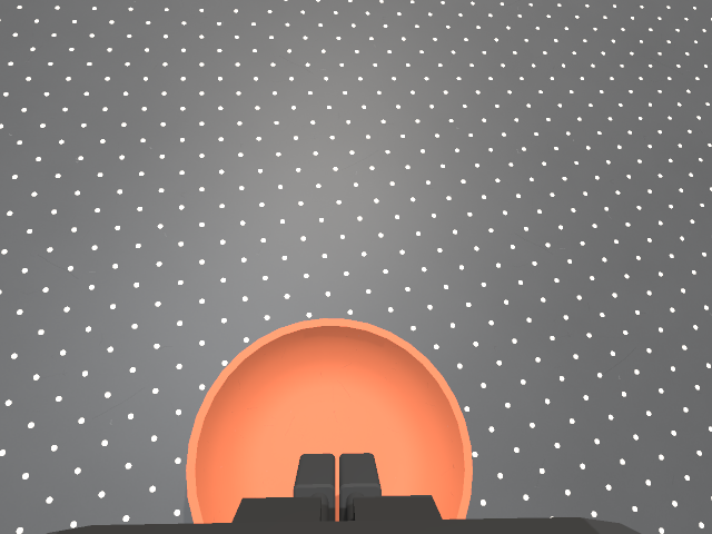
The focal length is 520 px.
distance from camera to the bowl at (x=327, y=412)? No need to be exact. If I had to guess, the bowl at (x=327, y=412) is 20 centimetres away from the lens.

Approximately 21 centimetres

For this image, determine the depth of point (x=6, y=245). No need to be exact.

Approximately 22 centimetres

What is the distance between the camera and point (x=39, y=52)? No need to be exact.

Approximately 25 centimetres

